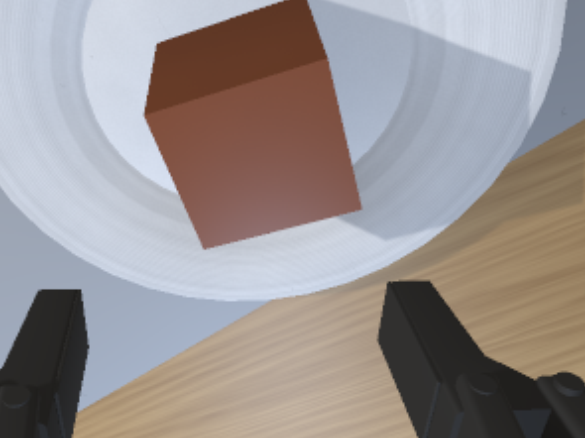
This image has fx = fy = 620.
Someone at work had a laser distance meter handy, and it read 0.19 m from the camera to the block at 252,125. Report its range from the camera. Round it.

That's 0.19 m.

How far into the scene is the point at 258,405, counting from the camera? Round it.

Depth: 0.38 m.

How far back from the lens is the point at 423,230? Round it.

The depth is 0.28 m.

